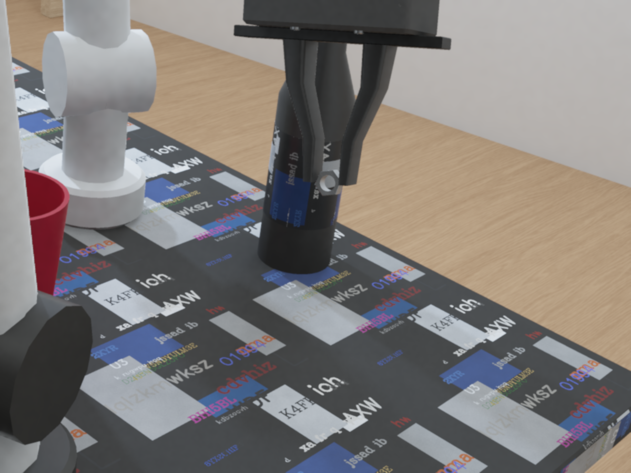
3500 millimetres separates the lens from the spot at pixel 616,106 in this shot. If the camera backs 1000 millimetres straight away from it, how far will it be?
That would be 4500 millimetres.
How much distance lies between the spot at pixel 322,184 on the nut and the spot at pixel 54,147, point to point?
Straight line: 515 millimetres.
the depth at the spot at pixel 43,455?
It's 629 millimetres away.
